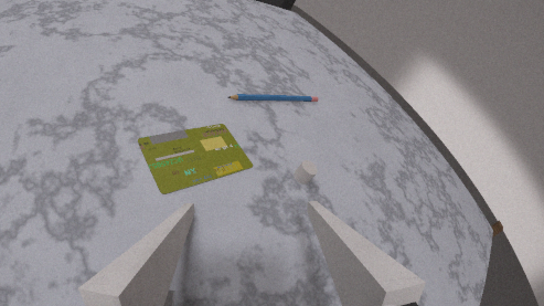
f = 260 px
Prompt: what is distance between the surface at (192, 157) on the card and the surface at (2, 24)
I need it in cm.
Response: They're about 33.4 cm apart.

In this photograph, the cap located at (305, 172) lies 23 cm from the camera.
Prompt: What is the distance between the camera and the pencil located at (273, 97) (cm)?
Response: That's 30.7 cm.

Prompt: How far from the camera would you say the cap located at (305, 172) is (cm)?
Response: You said it's 23 cm.

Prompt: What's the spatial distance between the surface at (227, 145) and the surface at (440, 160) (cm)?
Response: Straight line: 49.3 cm.

